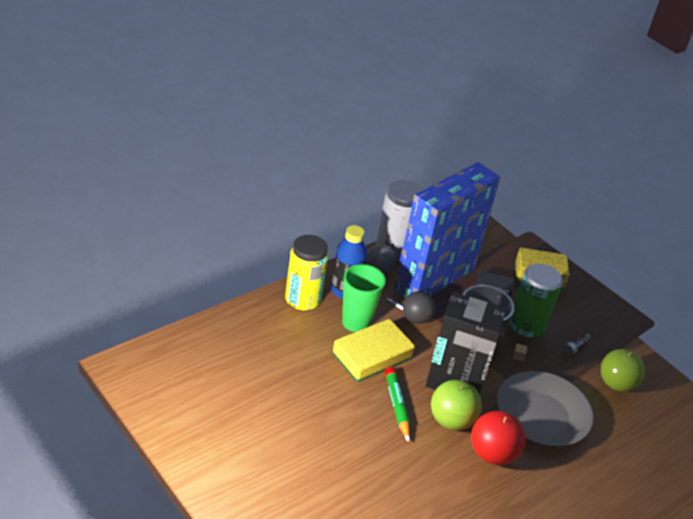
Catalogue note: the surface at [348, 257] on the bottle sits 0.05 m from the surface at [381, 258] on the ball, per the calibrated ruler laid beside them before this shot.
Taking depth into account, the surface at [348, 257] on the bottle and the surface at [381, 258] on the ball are 0.05 m apart.
